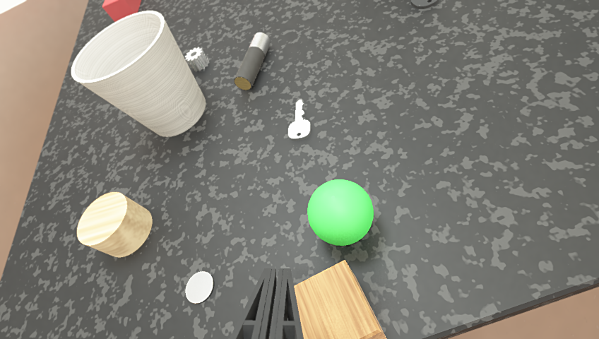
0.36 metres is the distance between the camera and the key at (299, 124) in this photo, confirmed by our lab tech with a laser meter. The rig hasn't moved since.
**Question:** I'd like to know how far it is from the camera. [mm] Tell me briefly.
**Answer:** The camera is 360 millimeters from the key at (299, 124).

